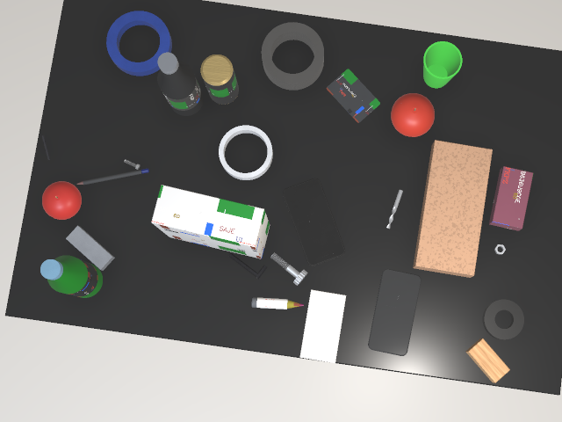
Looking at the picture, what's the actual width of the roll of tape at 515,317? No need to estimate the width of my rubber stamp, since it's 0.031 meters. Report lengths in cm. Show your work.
Depth ≈ 171.4 cm
Opposite edges: (483, 320), (523, 320)
Apparent size = 523 - 483 = 40 px
Focal length ≈ 1010 px
Real size = depth · apparent size / focal length = 171.4 · 40 / 1010 = 6.8 cm
